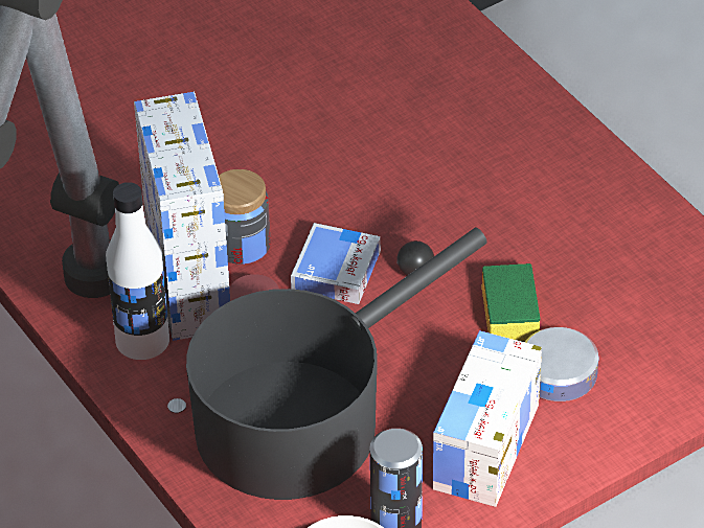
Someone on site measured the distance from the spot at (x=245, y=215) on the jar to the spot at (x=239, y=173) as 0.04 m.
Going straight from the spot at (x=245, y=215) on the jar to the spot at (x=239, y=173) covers 0.04 m.
